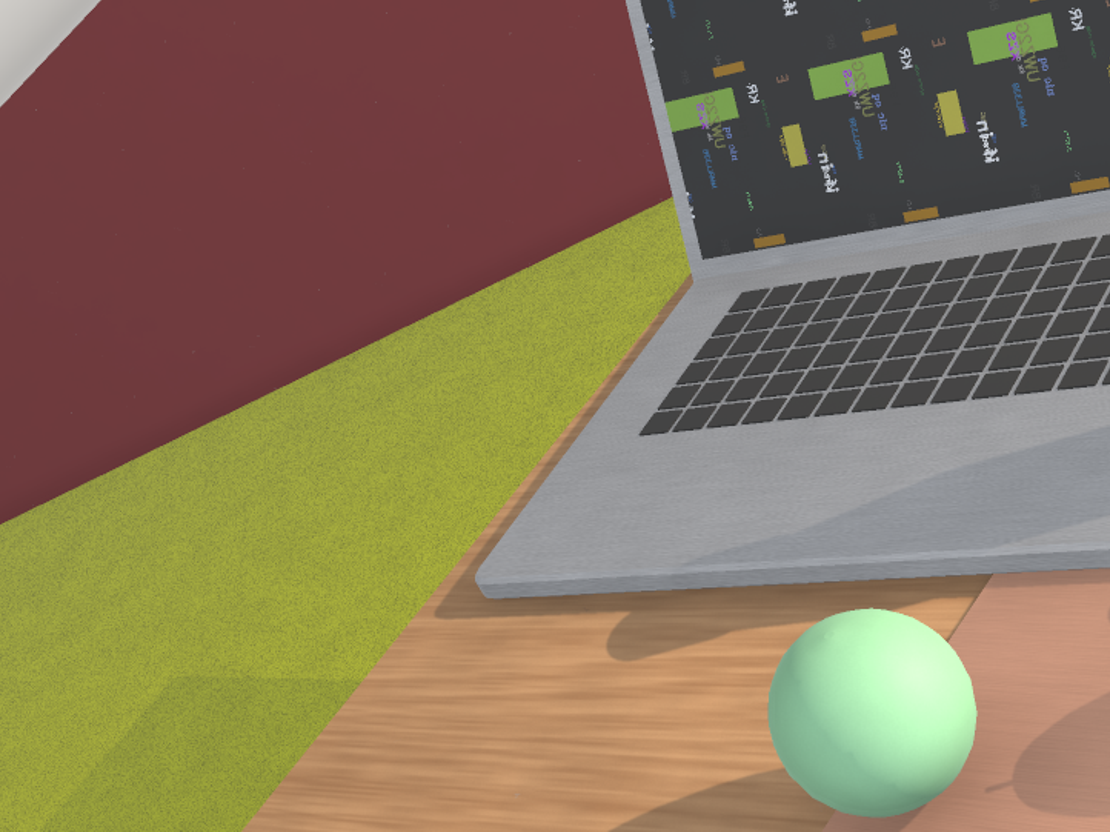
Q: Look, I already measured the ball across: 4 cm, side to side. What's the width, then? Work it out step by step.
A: True size: about 4.0 cm (as stated)
There's nothing to calculate: the width is 4.0 cm.
